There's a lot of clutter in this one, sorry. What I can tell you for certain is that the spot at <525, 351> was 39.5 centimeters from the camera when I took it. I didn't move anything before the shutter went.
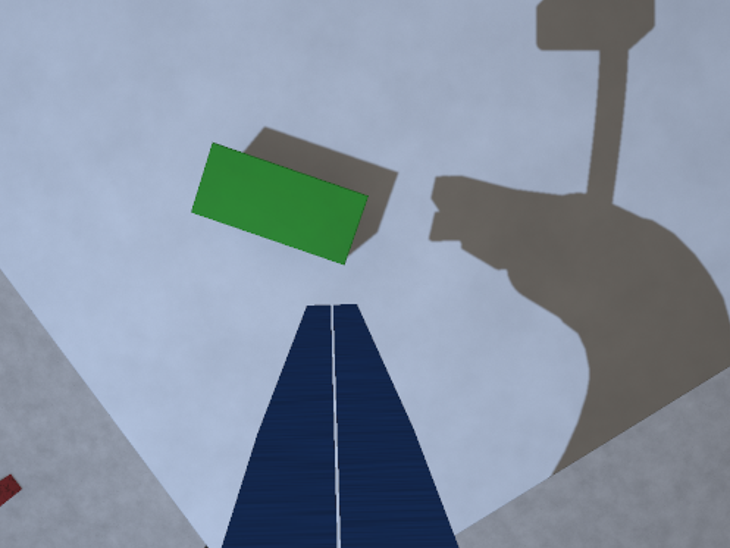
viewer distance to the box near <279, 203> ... 30.3 centimeters.
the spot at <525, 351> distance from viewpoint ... 39.5 centimeters.
